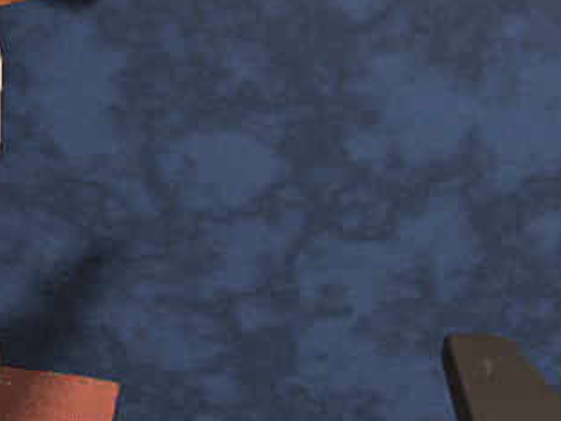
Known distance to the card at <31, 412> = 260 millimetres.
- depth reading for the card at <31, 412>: 260 millimetres
